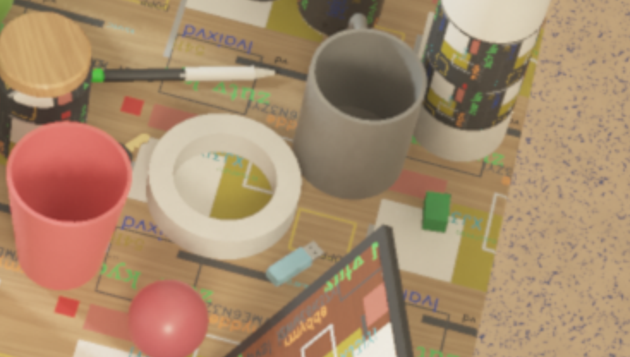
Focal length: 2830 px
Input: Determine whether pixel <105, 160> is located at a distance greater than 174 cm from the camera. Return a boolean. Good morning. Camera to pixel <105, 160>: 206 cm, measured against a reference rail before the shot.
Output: true
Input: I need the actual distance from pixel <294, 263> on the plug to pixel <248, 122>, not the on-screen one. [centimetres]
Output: 12 cm
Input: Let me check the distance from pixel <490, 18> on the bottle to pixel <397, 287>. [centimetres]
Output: 26 cm
